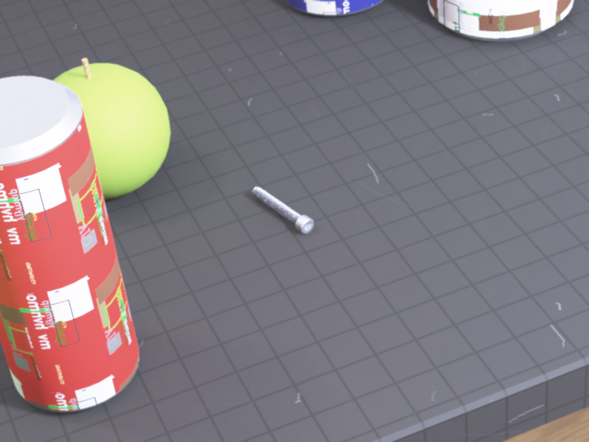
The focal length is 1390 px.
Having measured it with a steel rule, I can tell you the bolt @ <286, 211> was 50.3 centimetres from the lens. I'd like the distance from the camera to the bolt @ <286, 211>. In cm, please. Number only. 50.3
